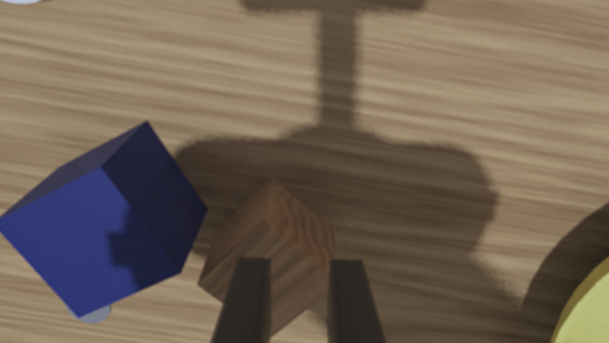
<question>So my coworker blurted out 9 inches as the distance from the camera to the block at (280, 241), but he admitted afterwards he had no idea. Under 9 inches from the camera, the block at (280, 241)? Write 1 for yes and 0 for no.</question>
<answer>1</answer>
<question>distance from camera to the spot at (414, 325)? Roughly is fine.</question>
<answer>about 9 inches</answer>
